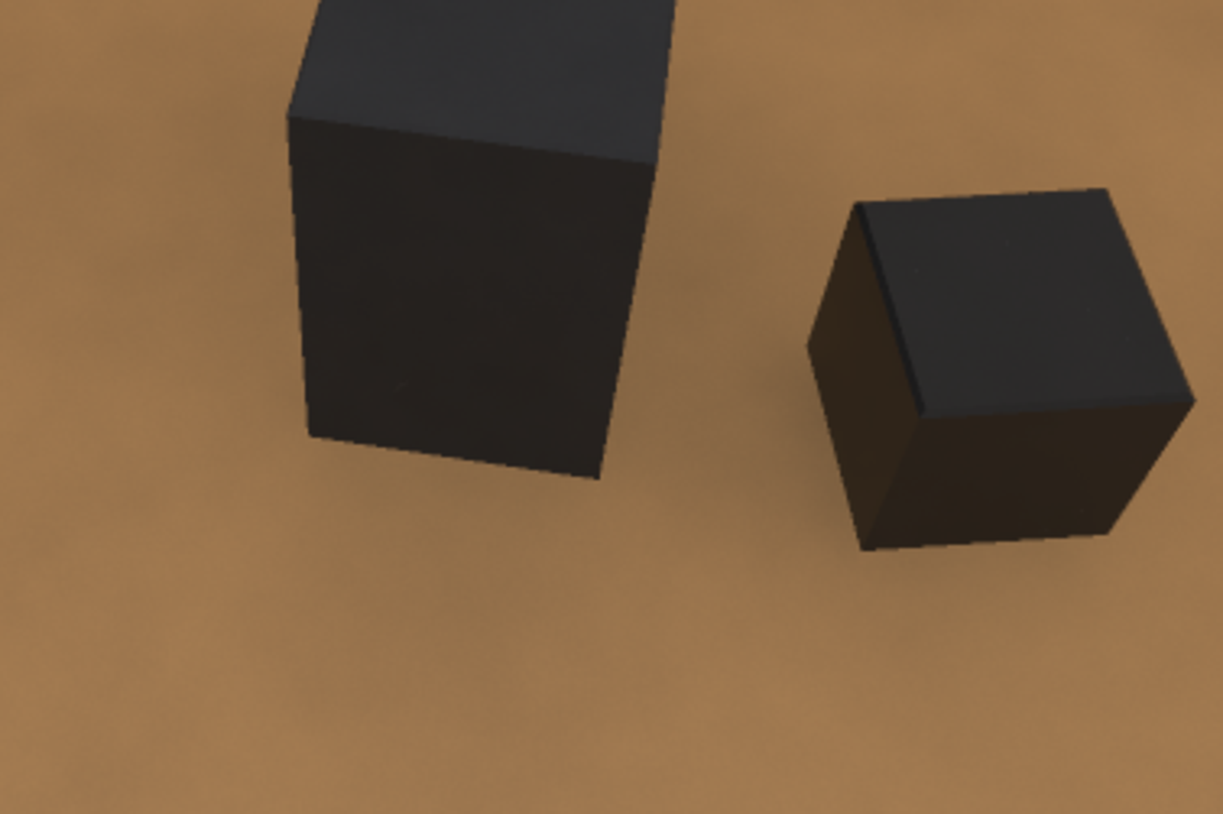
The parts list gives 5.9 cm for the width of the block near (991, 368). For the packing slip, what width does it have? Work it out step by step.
True size ≈ 5.9 cm (your figure)
So the width is 5.9 cm.
